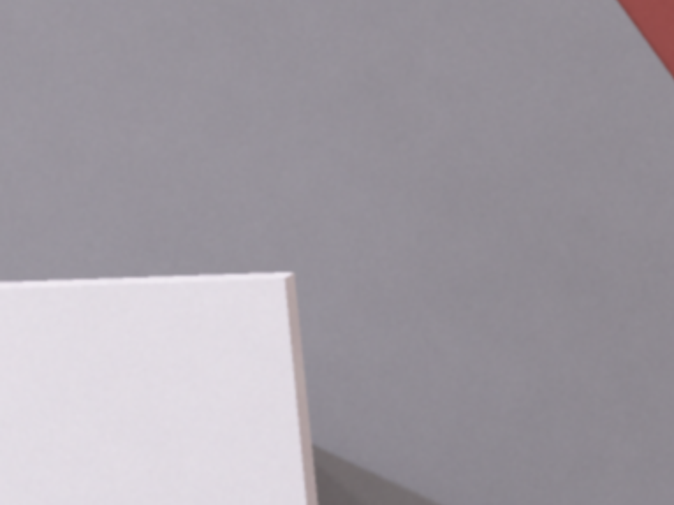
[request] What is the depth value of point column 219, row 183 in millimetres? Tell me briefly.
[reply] I'd estimate 223 millimeters.
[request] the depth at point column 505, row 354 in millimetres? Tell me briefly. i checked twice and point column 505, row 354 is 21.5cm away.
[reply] It's 215 millimeters away.
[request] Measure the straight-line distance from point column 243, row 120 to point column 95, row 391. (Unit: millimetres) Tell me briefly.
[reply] I get 91 millimeters.
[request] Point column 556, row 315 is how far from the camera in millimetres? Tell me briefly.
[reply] That's 220 millimeters.
